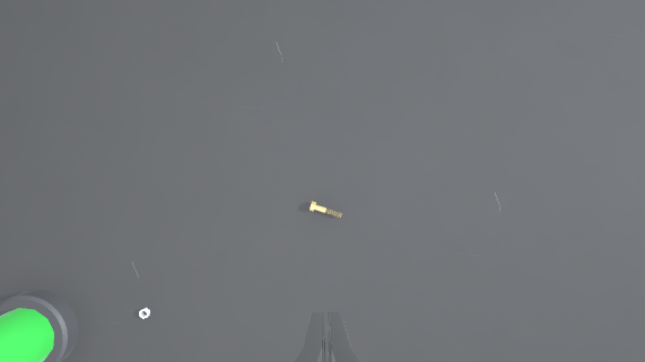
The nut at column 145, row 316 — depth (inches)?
15.7
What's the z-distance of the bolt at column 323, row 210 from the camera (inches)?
15.2
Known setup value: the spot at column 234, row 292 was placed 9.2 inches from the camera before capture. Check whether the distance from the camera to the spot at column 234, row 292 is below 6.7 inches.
No.
